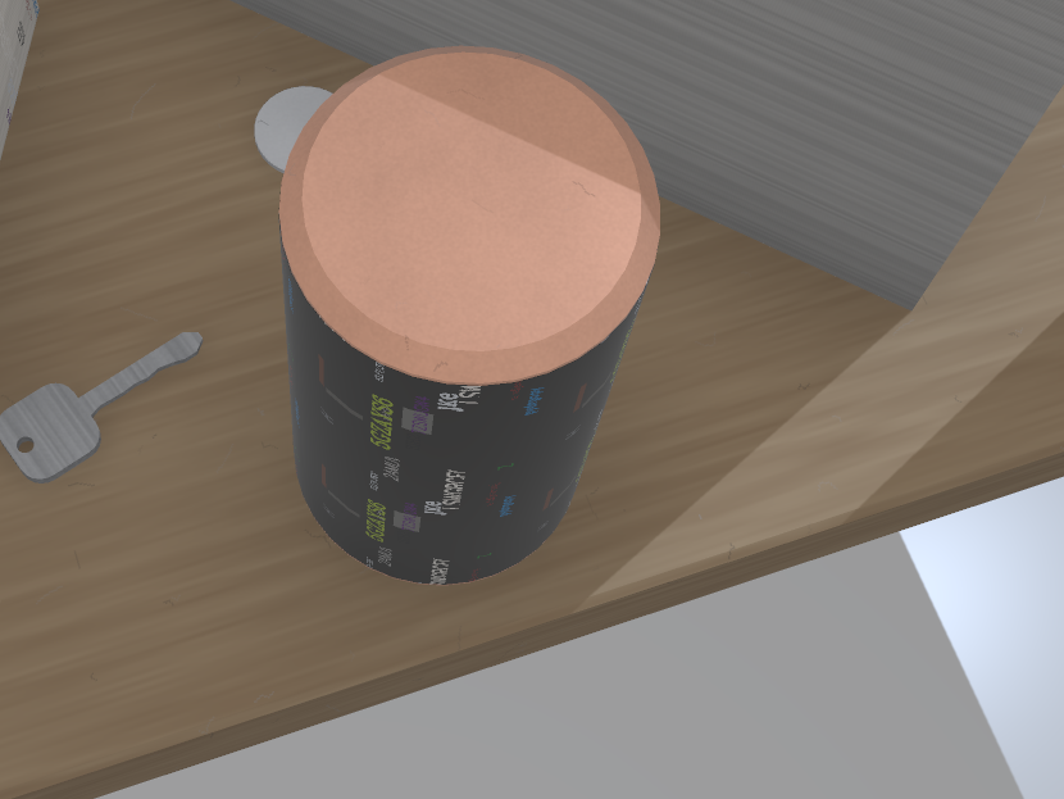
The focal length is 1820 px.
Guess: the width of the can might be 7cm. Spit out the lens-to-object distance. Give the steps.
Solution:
True span: about 6.5 cm
Endpoints: (281, 254), (616, 371)
Apparent span = sqrt((616 - 281)^2 + (371 - 254)^2) = 355 px
Depth = focal length * true span / apparent span = 1820 * 6.5 / 355 = 33.3 cm
